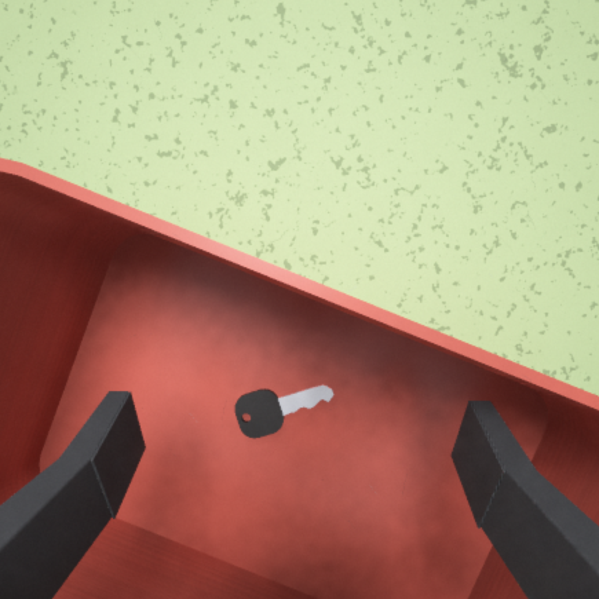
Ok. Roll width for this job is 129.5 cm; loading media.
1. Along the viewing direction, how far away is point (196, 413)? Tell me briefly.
Point (196, 413) sits 17.3 cm from the camera.
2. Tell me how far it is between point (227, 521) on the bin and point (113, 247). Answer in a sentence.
Between point (227, 521) on the bin and point (113, 247), the distance is 12.8 cm.
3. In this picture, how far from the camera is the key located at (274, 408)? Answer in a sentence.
The key located at (274, 408) is at a depth of 16.9 cm.
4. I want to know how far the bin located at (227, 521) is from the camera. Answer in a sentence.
The z-distance from the camera to the bin located at (227, 521) is 17.2 cm.
